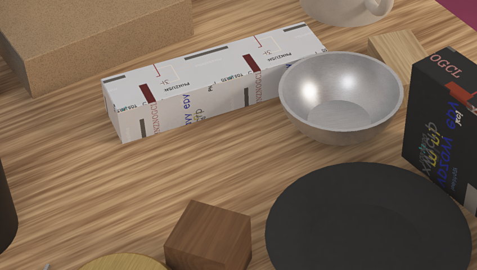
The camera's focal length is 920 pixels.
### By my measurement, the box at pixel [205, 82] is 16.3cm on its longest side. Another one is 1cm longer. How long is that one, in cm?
17.3cm.

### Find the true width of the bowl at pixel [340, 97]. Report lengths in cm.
Around 8.3cm.

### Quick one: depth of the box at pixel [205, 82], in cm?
Around 64cm.

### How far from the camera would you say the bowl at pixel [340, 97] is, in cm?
Around 66.2cm.

